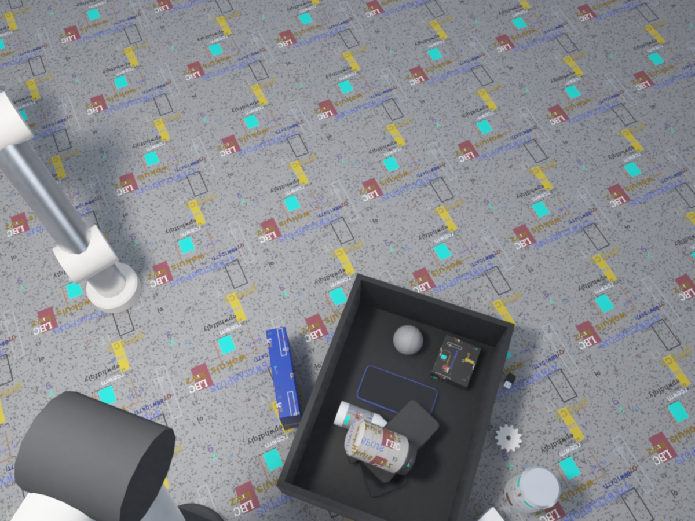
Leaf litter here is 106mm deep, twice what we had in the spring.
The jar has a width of 61mm.
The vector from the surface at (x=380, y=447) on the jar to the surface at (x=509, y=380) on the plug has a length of 320mm.
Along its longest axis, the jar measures 120mm.
